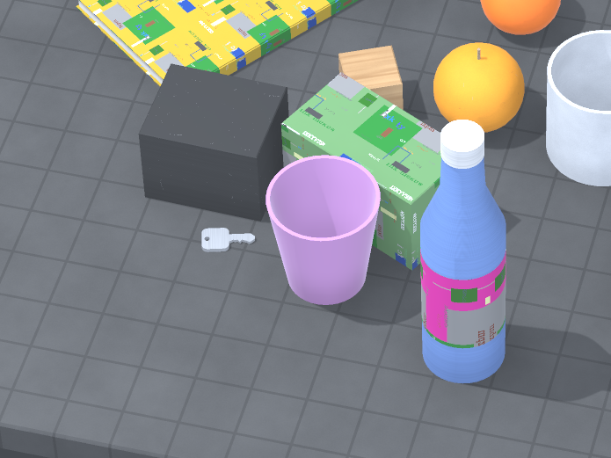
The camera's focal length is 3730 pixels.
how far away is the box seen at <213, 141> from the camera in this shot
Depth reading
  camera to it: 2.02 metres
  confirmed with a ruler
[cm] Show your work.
Depth ≈ 202.0 cm (given)
Answer: 202.0 cm
